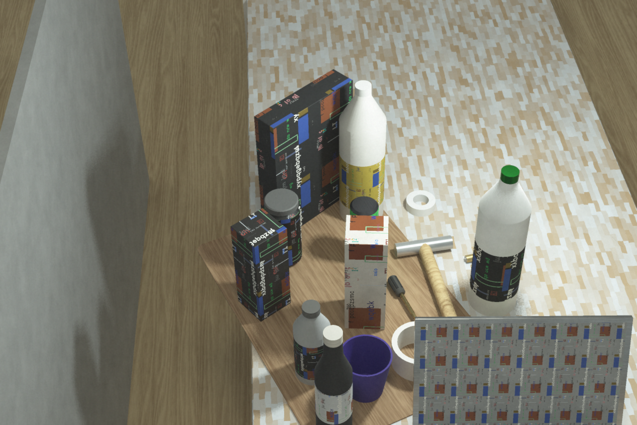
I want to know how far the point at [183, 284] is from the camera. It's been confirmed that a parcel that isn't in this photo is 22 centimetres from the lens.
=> ~279 centimetres
